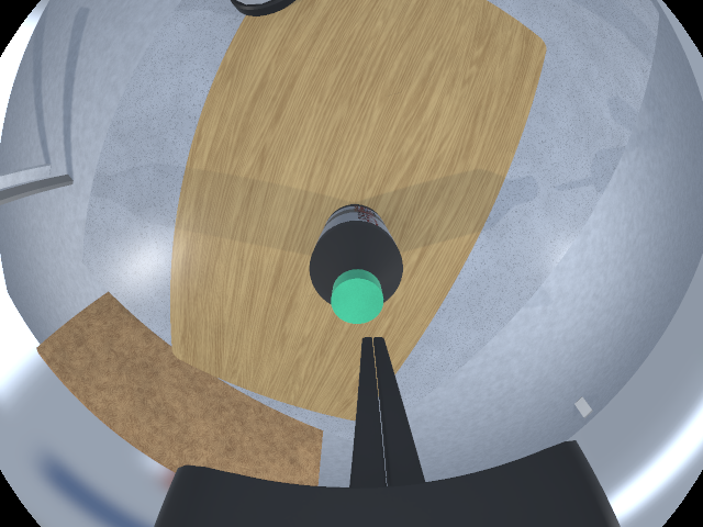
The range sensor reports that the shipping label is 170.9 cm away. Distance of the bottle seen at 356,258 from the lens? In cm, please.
15.8

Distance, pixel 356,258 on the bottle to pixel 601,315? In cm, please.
229.3

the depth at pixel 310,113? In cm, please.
23.3

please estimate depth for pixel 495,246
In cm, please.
28.5

